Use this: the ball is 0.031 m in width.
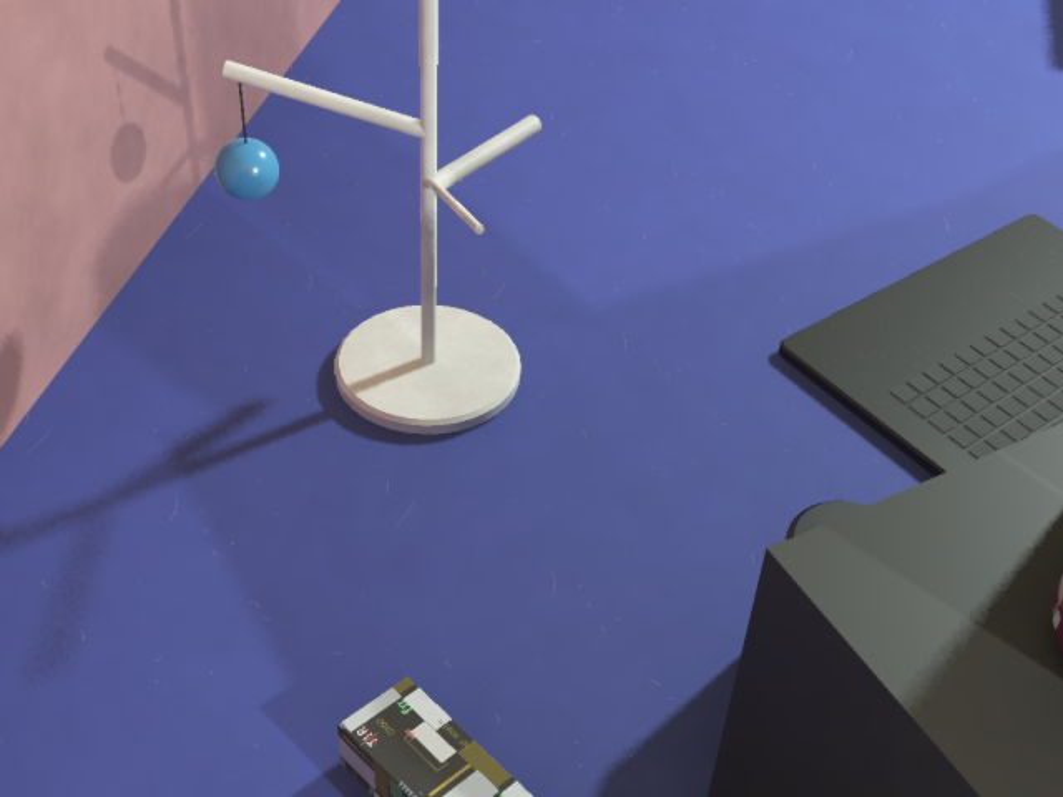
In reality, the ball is 0.031 m wide.
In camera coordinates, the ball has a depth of 0.723 m.
